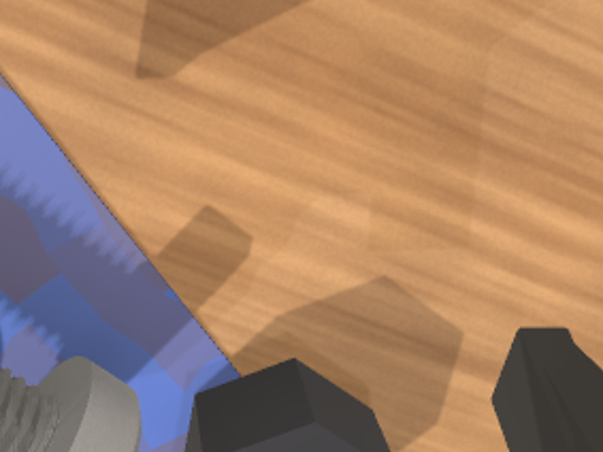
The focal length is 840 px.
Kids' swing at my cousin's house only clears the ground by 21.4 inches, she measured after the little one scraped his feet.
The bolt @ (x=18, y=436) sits 5.8 inches from the camera.
